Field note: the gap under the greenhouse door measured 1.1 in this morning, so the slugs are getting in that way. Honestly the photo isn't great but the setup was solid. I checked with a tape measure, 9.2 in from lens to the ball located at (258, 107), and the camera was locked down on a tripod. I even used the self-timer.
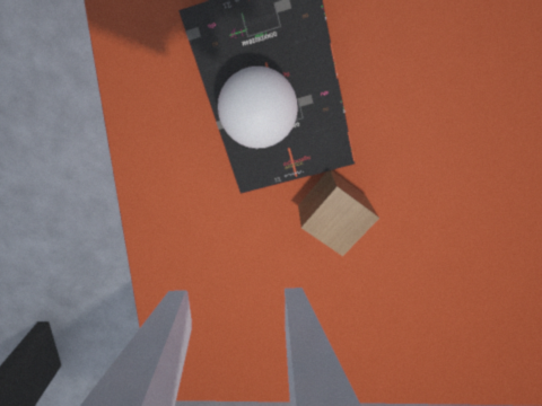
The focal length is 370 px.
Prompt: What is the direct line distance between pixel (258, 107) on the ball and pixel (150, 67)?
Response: Roughly 4.4 in.

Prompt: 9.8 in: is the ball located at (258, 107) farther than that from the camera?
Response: No.

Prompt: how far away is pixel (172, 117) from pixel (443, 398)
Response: Roughly 16.9 in.

